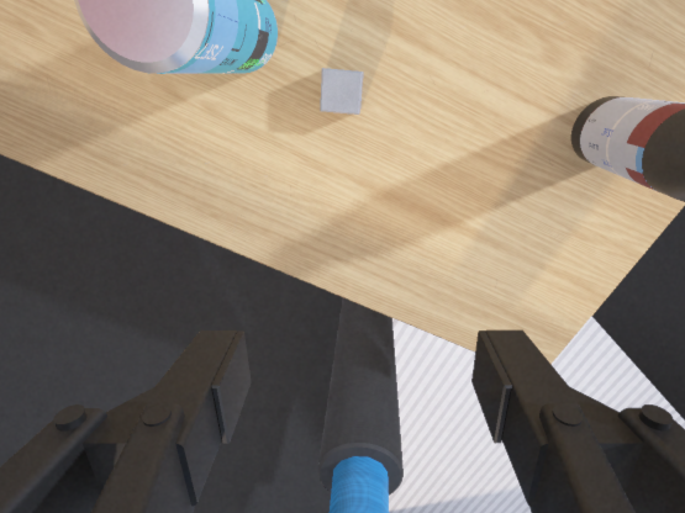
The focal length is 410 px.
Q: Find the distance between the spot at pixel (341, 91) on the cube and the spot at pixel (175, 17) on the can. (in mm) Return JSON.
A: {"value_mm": 125}
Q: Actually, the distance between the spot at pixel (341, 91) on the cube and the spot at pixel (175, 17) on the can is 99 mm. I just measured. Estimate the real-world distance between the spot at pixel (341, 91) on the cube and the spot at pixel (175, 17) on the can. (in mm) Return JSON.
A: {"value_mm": 99}
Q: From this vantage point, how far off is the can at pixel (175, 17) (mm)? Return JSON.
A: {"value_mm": 128}
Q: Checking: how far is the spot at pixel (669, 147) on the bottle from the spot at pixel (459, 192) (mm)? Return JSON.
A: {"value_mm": 110}
